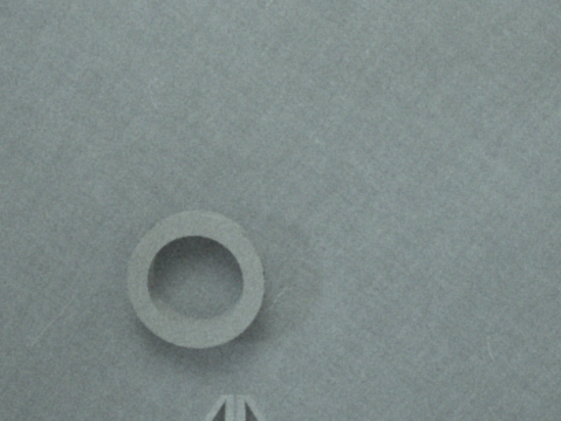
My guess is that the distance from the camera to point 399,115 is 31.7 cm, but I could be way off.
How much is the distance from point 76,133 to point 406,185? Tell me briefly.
approx 26.2 cm
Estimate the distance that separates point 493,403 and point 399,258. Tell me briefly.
14.8 cm or so.
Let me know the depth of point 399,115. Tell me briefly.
42.9 cm.
